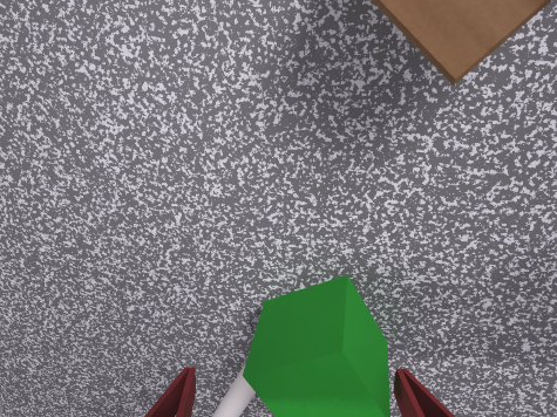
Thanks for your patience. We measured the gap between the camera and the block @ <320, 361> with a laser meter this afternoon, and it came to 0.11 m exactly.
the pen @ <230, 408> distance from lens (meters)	0.16
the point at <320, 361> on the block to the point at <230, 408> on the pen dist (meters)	0.07
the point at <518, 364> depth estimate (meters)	0.14
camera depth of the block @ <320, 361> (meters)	0.11
